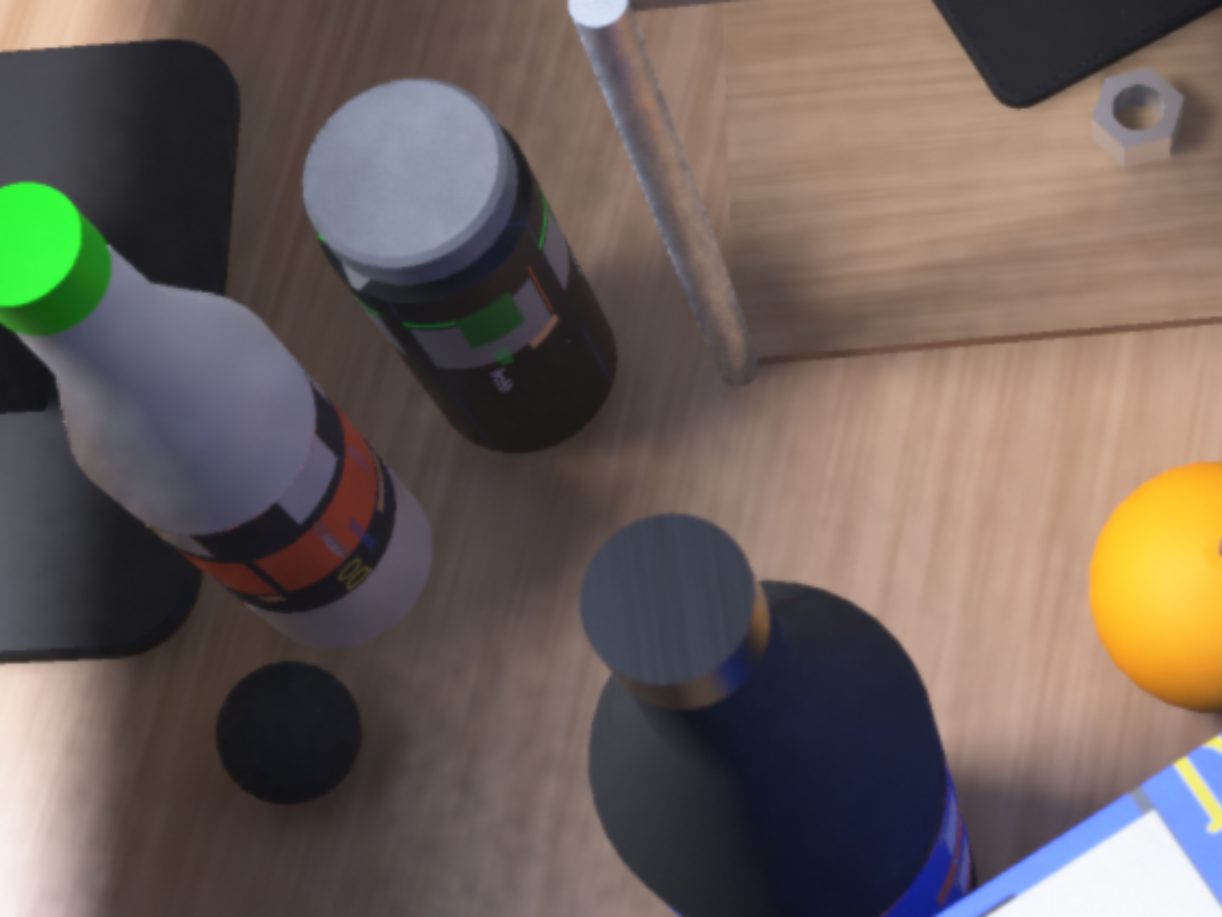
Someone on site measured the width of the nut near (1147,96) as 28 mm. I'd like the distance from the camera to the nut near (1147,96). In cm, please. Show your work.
True span ≈ 2.8 cm (given)
Opposite edges: (1093, 117), (1181, 117)
Apparent span = 1181 − 1093 = 88 px
Focal length ≈ 2250 px
Depth = focal length × true span ÷ apparent span = 2250 × 2.8 ÷ 88 = 71.6 cm
